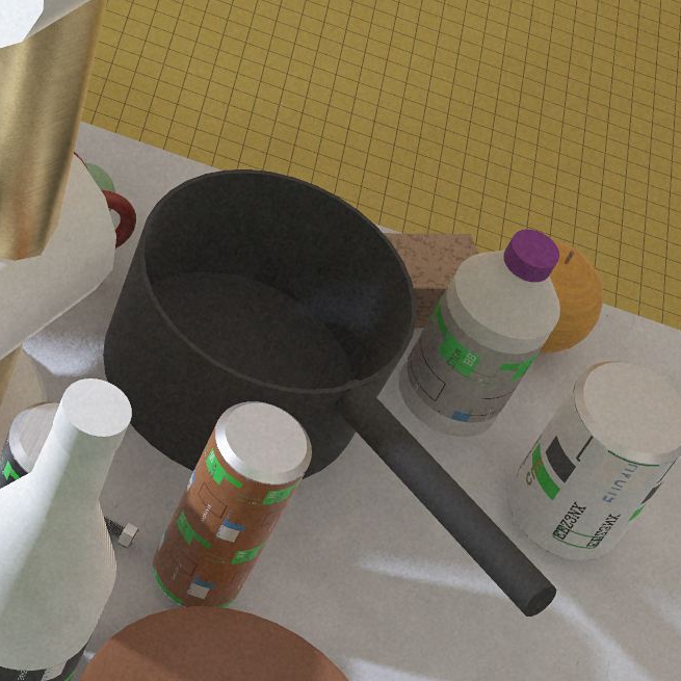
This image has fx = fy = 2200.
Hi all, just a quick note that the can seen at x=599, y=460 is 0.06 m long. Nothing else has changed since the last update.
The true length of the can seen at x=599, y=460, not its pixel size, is 0.06 m.
